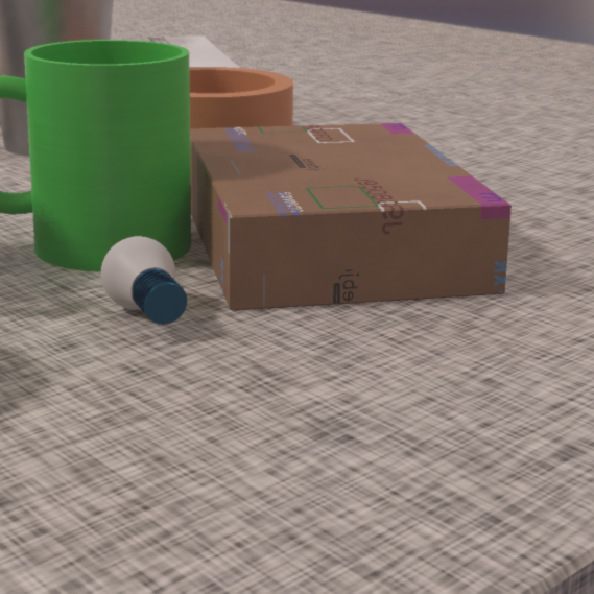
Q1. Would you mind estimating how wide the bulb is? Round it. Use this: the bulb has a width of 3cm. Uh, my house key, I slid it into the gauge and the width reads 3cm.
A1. 3cm

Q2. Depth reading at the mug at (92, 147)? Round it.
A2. About 52cm

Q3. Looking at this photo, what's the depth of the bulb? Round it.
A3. About 47cm

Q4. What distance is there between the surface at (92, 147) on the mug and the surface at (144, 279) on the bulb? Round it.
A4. About 9cm

